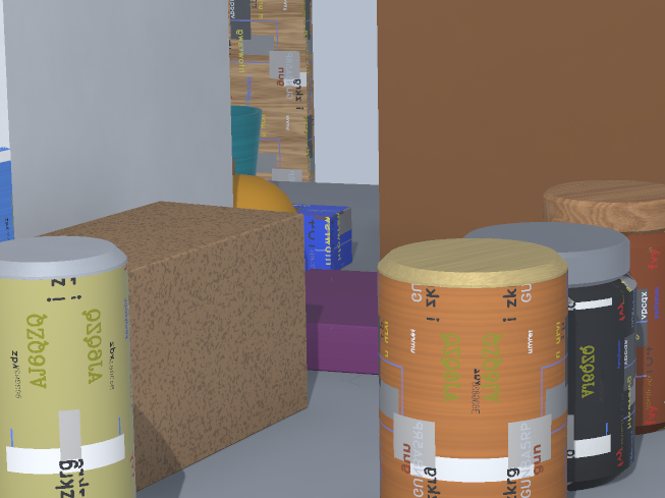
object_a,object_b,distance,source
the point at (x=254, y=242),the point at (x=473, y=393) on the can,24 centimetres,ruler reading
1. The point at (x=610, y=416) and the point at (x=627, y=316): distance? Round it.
5 centimetres.
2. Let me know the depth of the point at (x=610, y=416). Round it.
104 centimetres.
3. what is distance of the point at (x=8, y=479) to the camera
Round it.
84 centimetres.
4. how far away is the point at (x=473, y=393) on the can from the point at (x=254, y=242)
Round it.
24 centimetres.
